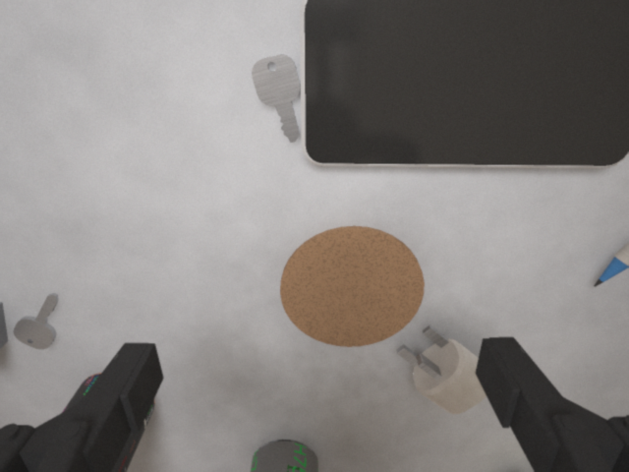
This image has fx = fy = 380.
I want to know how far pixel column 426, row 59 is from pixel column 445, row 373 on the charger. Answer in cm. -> Approximately 17.2 cm
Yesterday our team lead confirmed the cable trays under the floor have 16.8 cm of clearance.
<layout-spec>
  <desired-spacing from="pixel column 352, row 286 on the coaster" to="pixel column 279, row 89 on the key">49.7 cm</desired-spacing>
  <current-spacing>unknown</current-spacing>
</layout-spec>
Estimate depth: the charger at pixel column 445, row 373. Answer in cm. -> Approximately 22.7 cm
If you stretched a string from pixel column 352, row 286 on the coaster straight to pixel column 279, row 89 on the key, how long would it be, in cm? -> Approximately 11.6 cm
